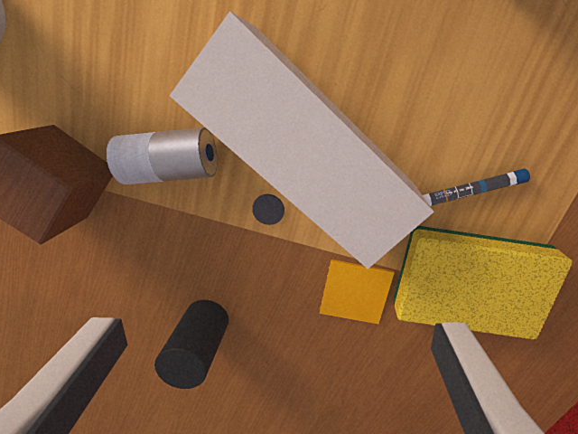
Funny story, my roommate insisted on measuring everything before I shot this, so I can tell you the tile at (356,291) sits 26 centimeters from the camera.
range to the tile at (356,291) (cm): 26
